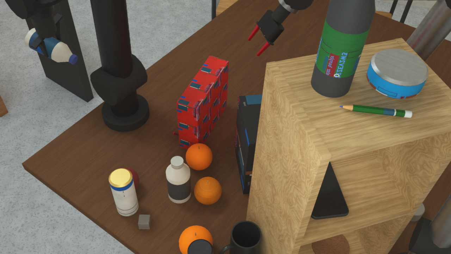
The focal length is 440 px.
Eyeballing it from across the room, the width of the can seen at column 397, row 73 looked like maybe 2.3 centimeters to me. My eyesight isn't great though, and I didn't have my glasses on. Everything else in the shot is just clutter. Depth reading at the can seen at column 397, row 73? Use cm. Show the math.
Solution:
True span ≈ 8.2 cm
Edge pixels: (369, 63), (424, 84)
Span in pixels = sqrt((424 - 369)^2 + (84 - 63)^2) = 59 px
Depth = focal length * true span / span in pixels = 440 * 8.2 / 59 = 61.2 cm
